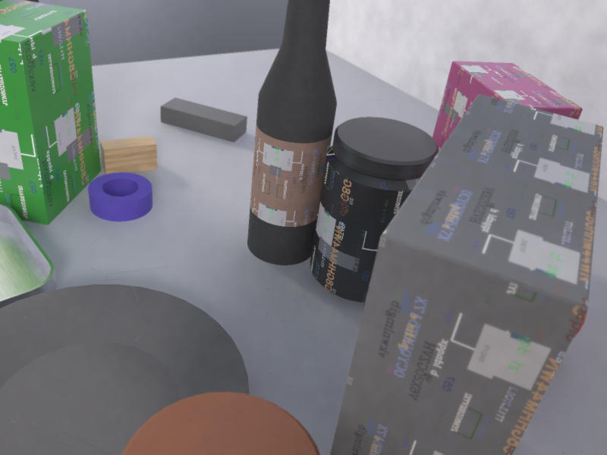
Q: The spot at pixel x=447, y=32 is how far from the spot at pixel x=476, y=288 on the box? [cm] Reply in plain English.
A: Straight-line distance, the spot at pixel x=476, y=288 on the box to the spot at pixel x=447, y=32: 69.6 cm.
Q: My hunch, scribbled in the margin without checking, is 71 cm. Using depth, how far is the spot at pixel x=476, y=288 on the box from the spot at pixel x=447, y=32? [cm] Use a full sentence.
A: The direct distance between the spot at pixel x=476, y=288 on the box and the spot at pixel x=447, y=32 works out to 69.6 cm.
